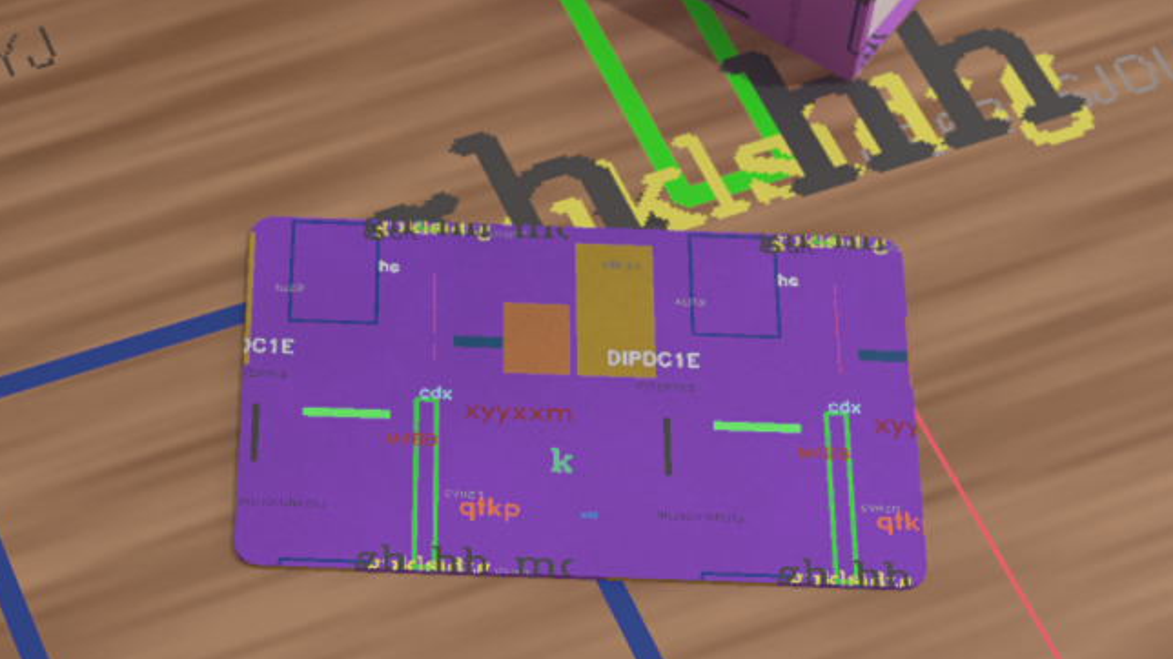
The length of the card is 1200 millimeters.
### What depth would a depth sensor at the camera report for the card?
467 millimeters

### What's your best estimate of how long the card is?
I think there's been a mix-up: it looks like 86 millimeters, not 1200 millimeters.

